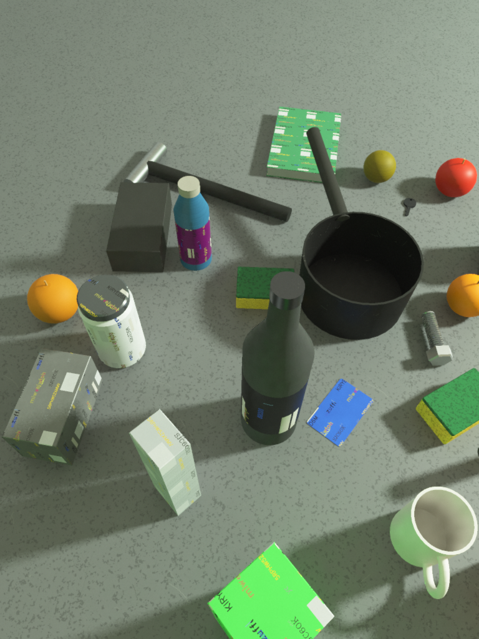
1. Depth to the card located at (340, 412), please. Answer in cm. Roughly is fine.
71 cm
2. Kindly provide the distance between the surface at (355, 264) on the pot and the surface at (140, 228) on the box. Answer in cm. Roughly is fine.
35 cm
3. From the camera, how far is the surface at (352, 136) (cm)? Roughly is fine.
102 cm
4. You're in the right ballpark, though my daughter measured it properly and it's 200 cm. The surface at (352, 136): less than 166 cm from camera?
No
